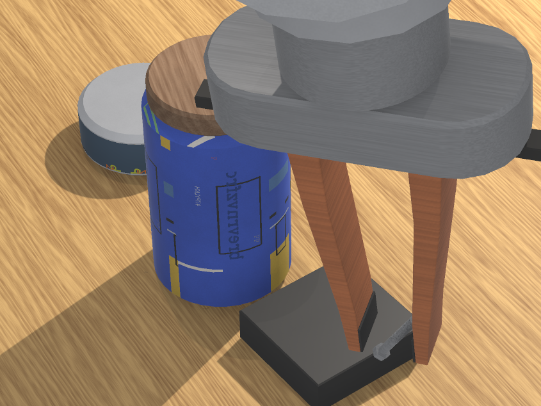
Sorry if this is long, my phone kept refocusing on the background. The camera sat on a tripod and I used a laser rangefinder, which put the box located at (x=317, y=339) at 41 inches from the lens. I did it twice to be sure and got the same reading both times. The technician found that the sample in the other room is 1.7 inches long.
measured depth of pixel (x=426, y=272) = 26.7 inches.
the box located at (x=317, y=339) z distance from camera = 41 inches.
